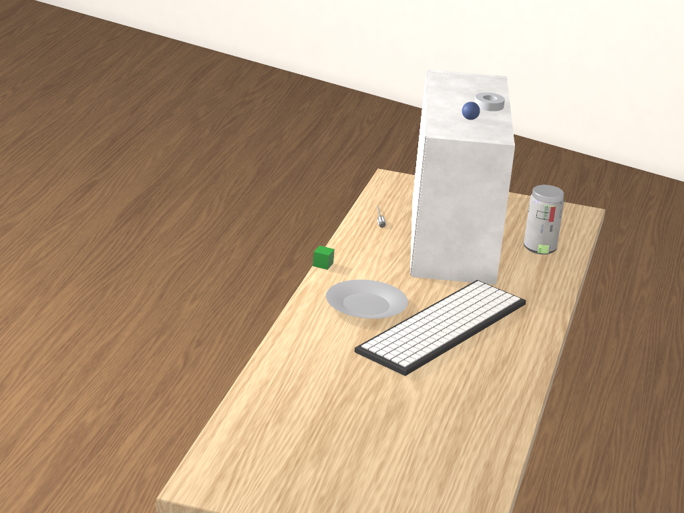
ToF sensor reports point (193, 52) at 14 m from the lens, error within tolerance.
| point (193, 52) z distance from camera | 14 m |
